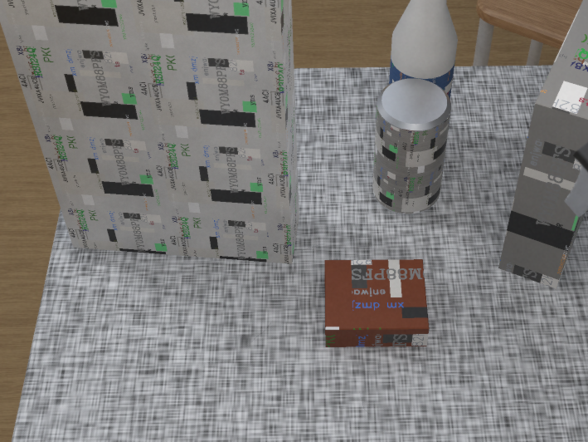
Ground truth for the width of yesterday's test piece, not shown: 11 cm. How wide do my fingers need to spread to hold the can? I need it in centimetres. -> 6.4 centimetres.
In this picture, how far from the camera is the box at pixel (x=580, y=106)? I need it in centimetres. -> 72.9 centimetres.
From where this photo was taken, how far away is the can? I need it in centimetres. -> 85.5 centimetres.
